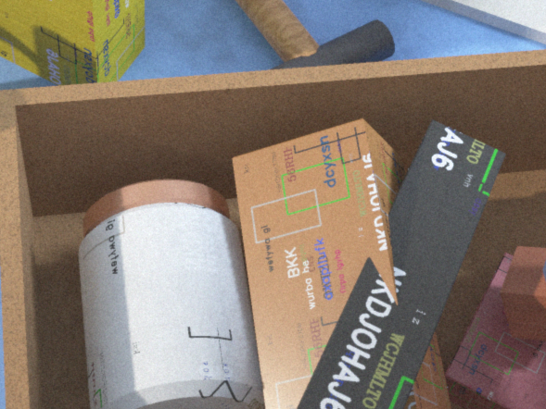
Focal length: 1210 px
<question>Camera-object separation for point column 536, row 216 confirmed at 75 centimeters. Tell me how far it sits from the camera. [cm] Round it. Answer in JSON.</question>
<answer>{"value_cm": 75}</answer>
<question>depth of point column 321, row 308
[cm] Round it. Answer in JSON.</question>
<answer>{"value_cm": 61}</answer>
